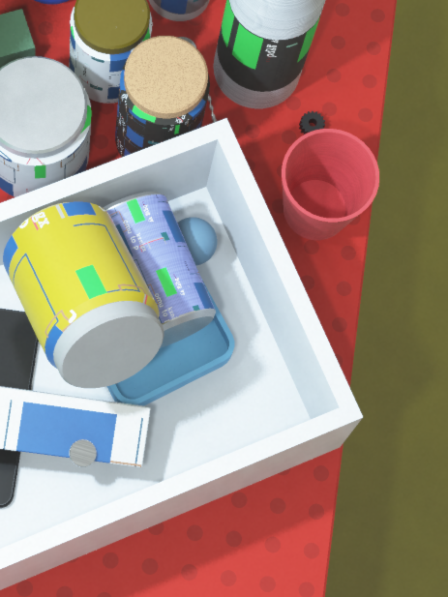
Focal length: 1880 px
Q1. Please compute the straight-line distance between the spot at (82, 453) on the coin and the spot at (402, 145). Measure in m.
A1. about 0.97 m

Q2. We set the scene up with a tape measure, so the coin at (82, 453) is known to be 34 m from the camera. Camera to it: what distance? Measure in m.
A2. About 1.46 m, going by the photo. Is 34 m a typo?

